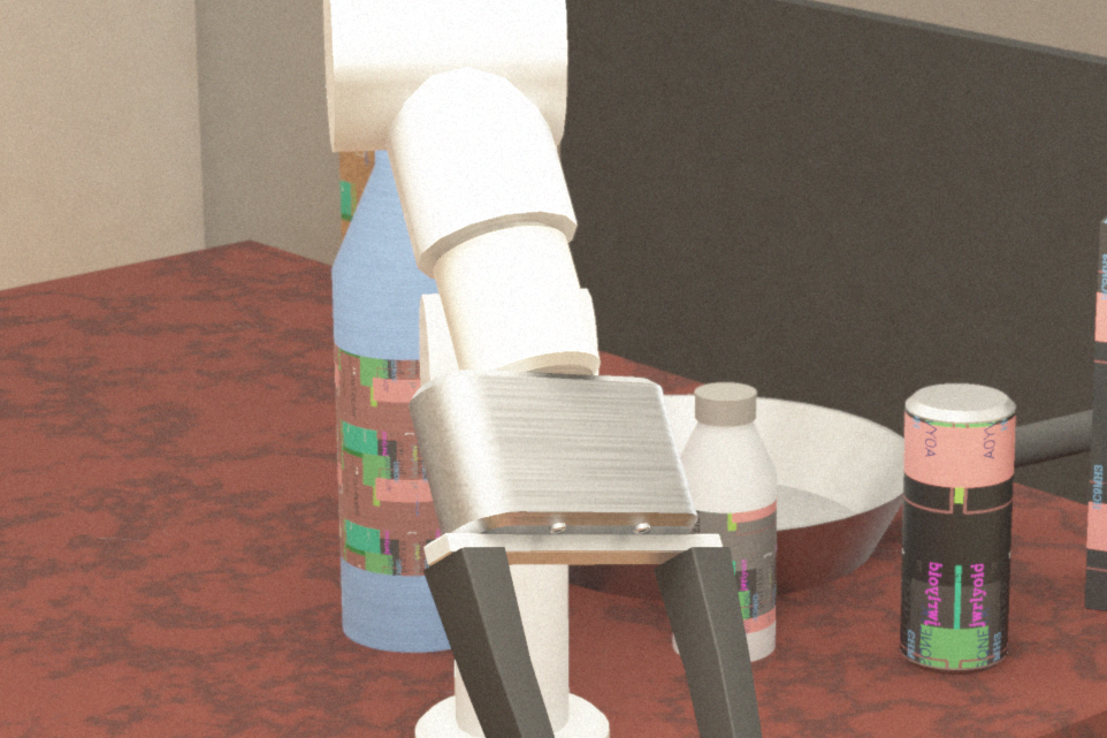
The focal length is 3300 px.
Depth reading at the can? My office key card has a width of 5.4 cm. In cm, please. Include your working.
Actual size ≈ 5.2 cm
Endpoints: (902, 527), (1010, 530)
Size in pixels = √((1010 - 902)² + (530 - 527)²) = 108 px
Depth = focal length · actual size / size in pixels = 3300 · 5.2 / 108 = 158.9 cm
